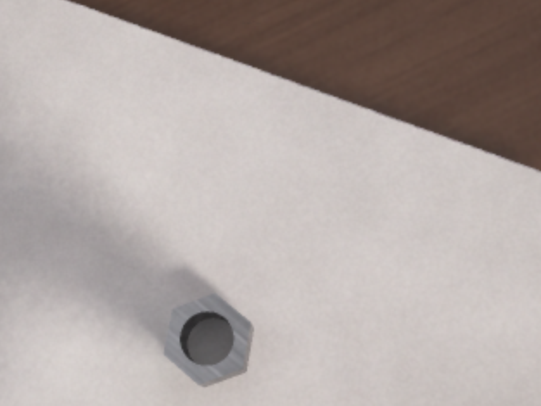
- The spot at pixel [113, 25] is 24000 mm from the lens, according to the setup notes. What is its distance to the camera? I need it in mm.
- That 24000 mm doesn't fit this picture. I'd estimate 169 mm.
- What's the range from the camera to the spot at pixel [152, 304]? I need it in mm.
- 146 mm
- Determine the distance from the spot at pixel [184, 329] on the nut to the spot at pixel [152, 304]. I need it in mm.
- 12 mm
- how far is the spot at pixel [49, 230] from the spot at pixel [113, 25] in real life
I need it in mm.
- 52 mm
